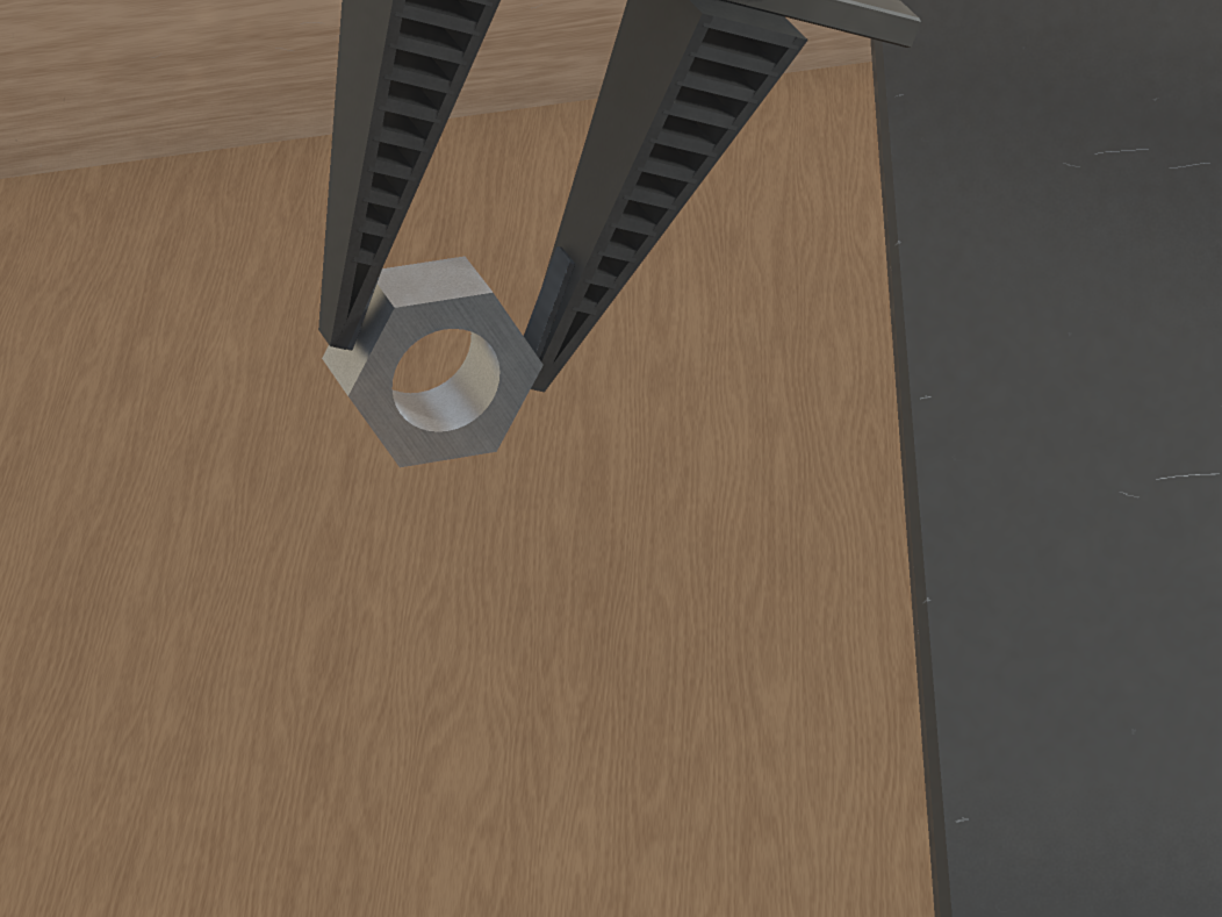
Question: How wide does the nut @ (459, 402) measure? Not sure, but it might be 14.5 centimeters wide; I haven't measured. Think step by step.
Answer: Depth ≈ 95.0 cm
Endpoints: (363, 415), (505, 313)
Size in the image = √((505 - 363)² + (415 - 313)²) = 175 px
Focal length ≈ 5270 px
Real size = depth × size in the image / focal length = 95.0 × 175 / 5270 = 3.2 cm
